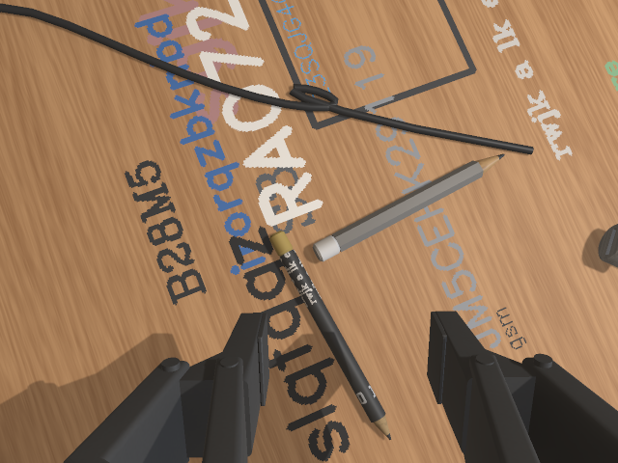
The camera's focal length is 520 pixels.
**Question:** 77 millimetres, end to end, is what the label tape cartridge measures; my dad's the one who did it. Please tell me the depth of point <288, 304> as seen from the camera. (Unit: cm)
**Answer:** 22.3 cm

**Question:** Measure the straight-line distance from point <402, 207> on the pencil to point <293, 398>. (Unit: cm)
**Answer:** 9.4 cm

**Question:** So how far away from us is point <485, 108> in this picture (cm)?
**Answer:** 24.6 cm

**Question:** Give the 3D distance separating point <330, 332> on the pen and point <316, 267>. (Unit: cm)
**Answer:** 2.9 cm

